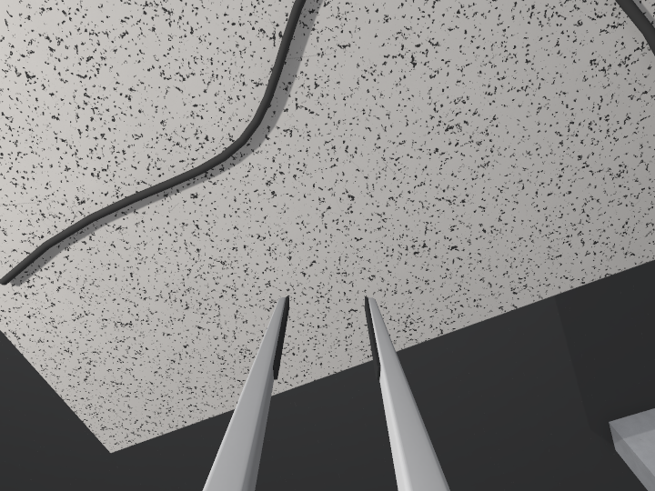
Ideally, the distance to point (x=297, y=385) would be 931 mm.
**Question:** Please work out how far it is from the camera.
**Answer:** 307 mm.

